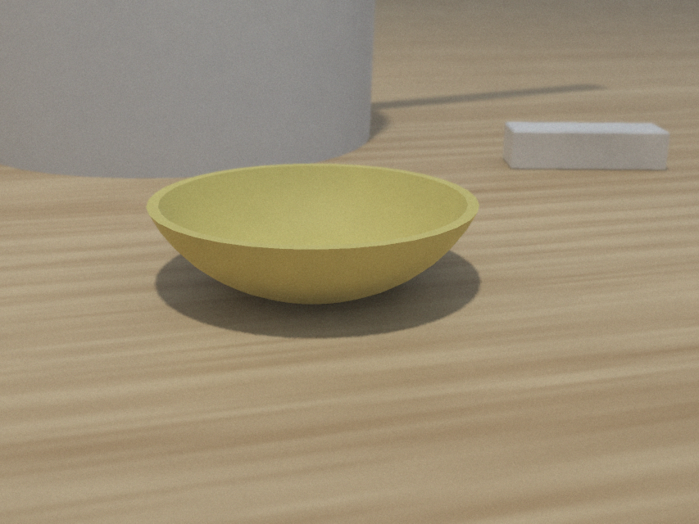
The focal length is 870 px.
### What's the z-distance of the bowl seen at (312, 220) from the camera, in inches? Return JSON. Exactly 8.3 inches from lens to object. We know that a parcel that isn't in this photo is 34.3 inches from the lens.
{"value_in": 8.3}

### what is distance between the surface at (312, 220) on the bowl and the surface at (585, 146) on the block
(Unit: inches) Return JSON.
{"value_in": 4.8}

